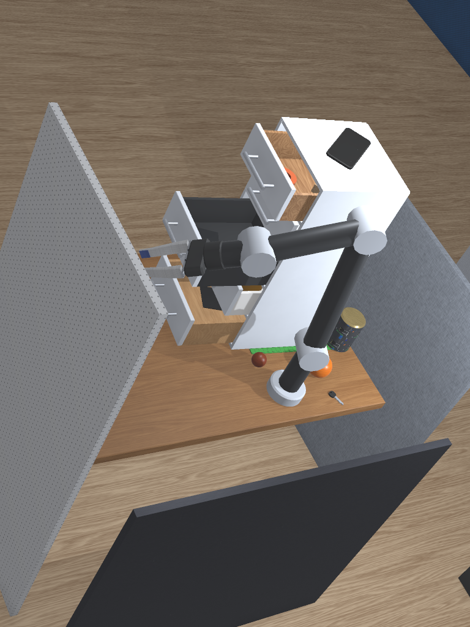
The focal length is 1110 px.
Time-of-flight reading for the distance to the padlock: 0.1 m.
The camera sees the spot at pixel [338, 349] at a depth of 3 m.
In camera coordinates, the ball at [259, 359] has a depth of 2.83 m.
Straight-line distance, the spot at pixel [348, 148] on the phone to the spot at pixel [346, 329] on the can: 0.54 m.
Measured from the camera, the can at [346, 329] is 2.94 m away.
